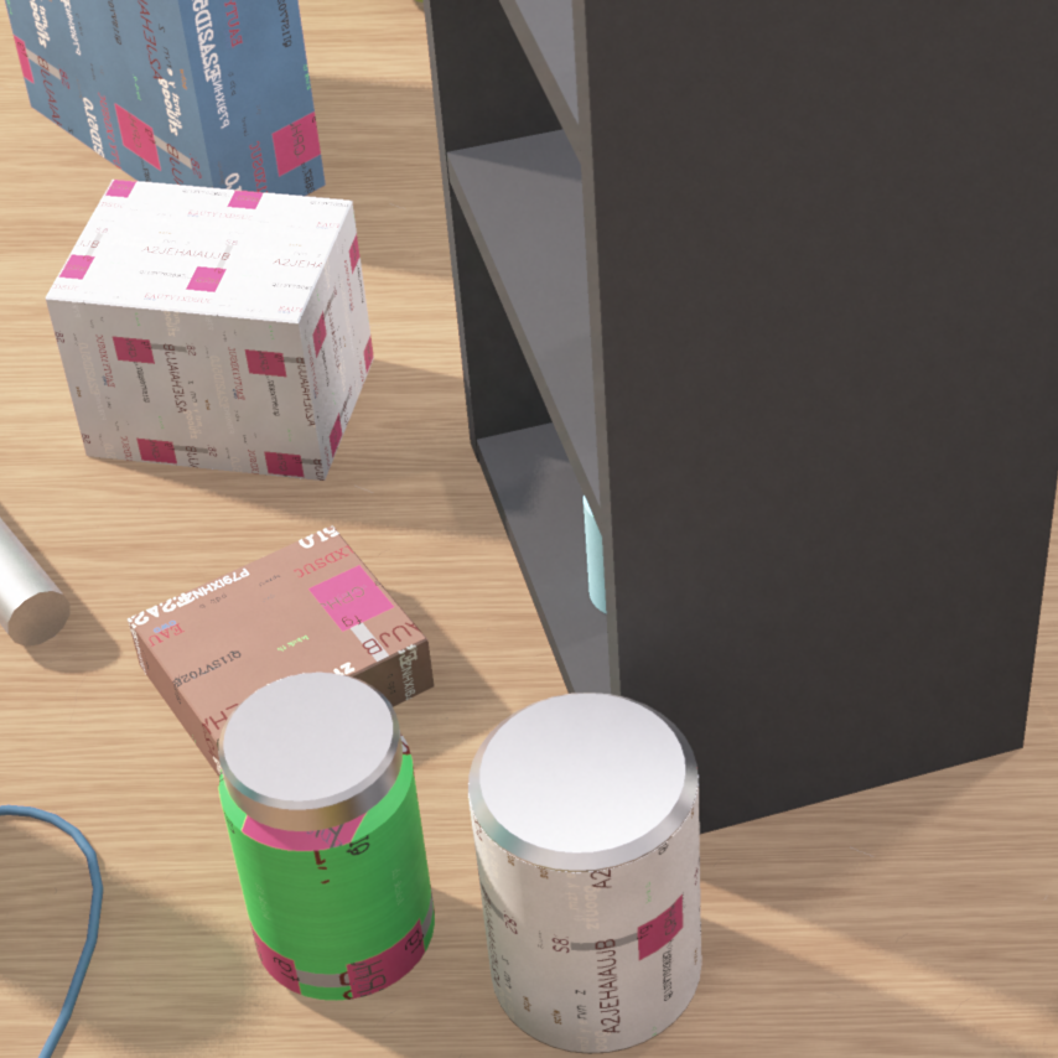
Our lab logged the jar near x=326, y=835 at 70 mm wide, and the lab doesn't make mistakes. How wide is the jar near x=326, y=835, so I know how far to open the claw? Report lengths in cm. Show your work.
True size = 7.0 cm (given)
No estimate is needed, so the answer is 7.0 cm.
